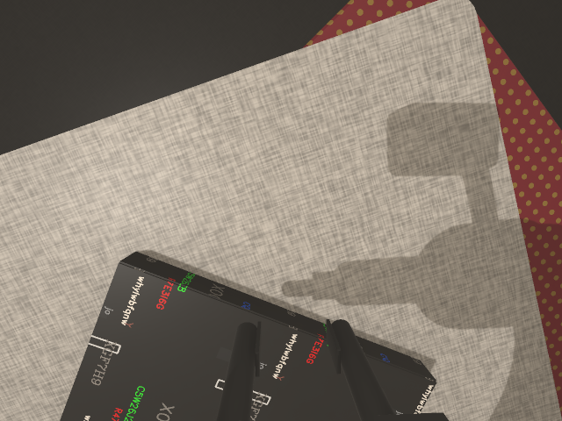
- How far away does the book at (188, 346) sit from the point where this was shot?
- 17.4 centimeters.
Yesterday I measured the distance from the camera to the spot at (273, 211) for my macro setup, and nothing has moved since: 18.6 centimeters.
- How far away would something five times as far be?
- 93 centimeters.
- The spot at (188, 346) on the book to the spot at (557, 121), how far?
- 115 centimeters.
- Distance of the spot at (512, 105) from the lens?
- 18.4 centimeters.
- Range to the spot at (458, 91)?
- 18 centimeters.
